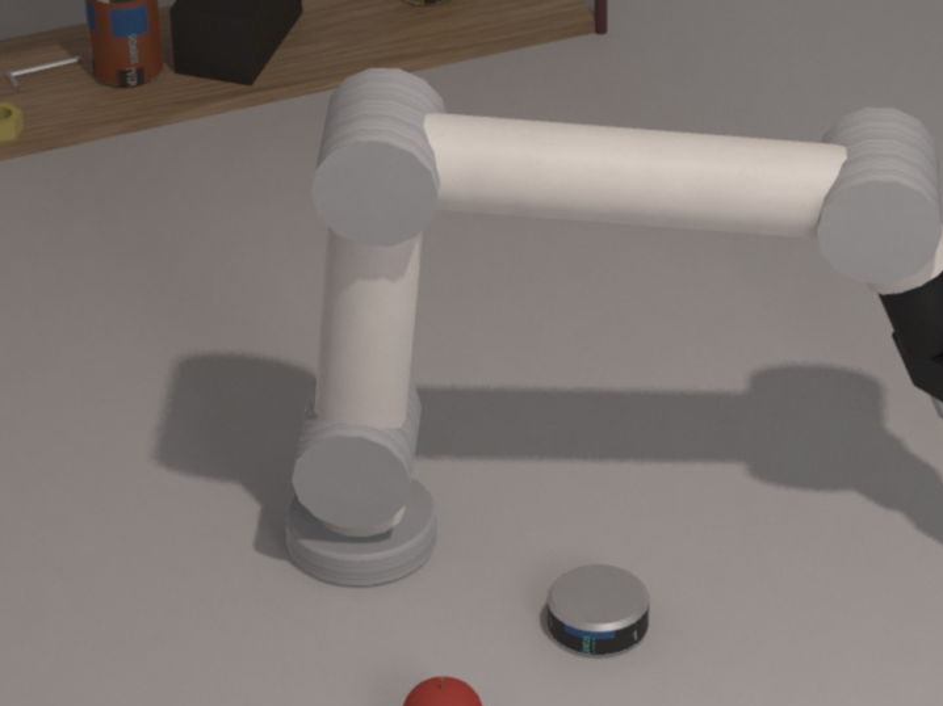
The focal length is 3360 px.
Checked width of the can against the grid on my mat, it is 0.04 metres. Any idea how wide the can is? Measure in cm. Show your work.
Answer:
Actual span = 4.0 cm (as stated)
Answer: 4.0 cm
